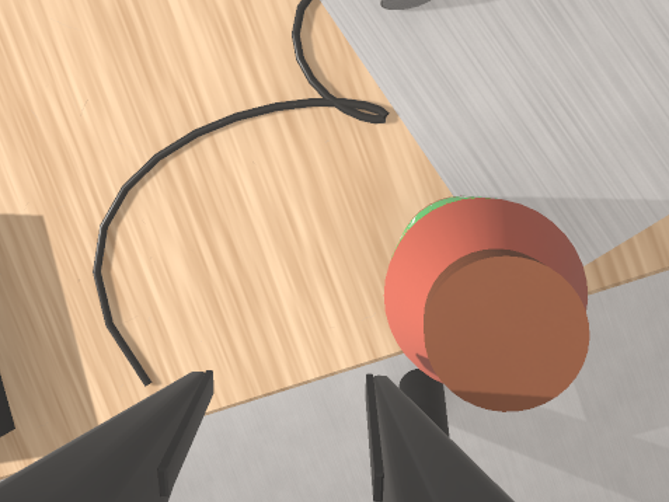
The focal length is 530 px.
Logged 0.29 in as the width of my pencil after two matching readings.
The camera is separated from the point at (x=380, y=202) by 9 in.
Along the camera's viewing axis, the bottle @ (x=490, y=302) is 4 in out.
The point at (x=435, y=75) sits 8 in from the camera.
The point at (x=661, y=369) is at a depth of 38 in.
